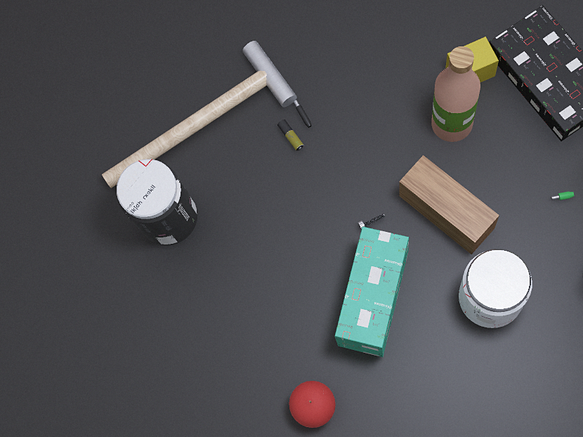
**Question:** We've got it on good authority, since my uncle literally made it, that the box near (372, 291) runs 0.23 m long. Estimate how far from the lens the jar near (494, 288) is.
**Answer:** approximately 1.85 m

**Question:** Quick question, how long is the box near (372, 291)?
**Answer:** 0.23 m

